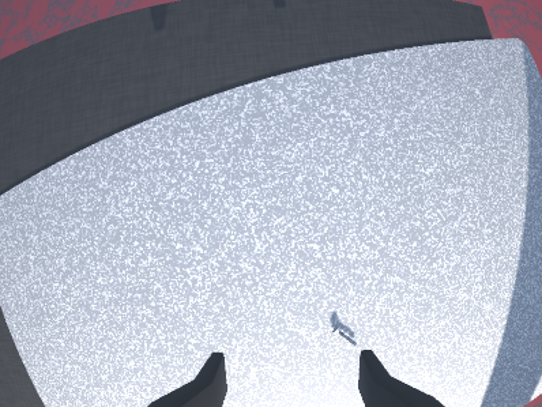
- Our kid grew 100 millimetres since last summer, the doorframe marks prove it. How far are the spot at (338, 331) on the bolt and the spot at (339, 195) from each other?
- ~104 millimetres
